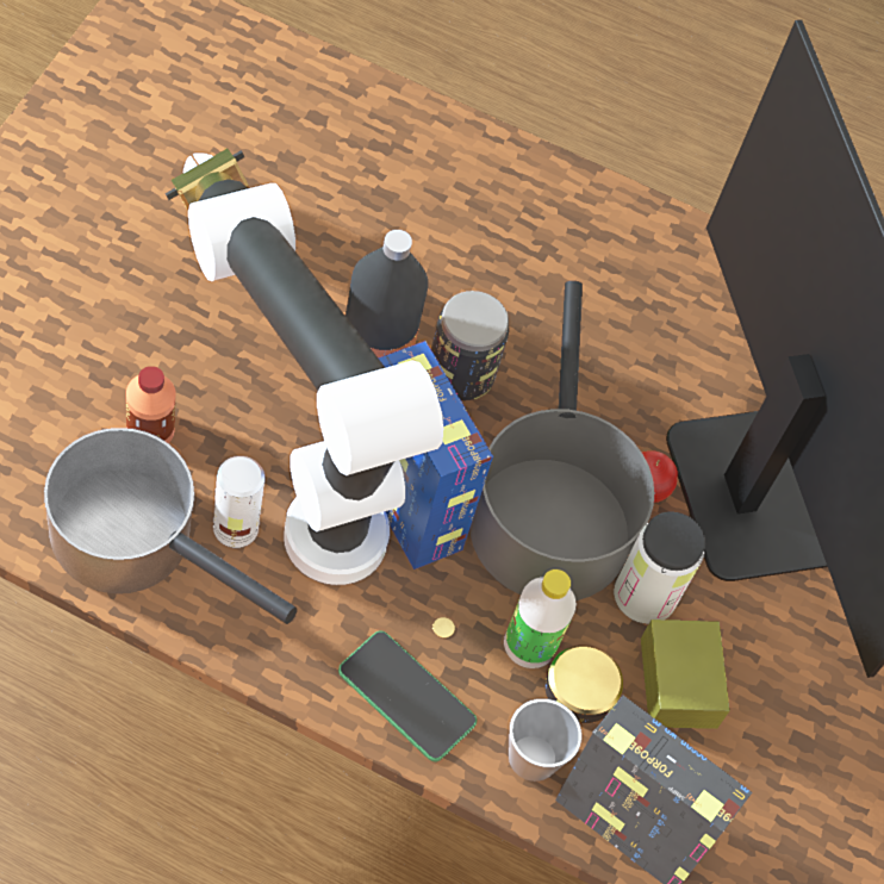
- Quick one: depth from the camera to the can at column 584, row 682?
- 2.23 m
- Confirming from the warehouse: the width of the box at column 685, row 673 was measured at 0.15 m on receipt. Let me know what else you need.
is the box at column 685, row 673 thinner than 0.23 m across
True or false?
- True
